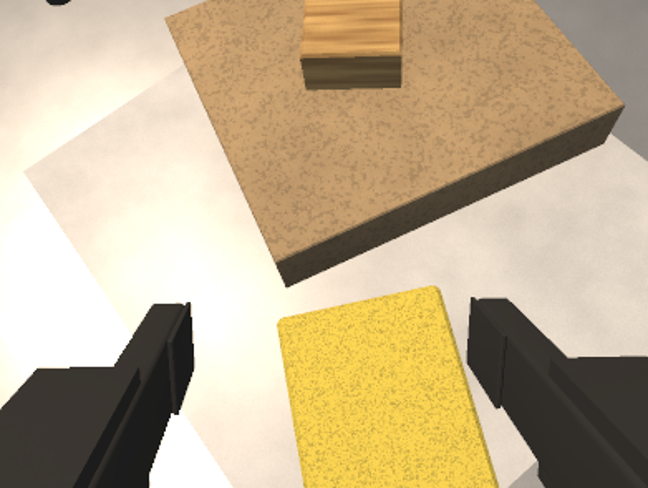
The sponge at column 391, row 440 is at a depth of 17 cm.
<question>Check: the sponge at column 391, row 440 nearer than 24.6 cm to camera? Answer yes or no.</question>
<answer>Yes.</answer>
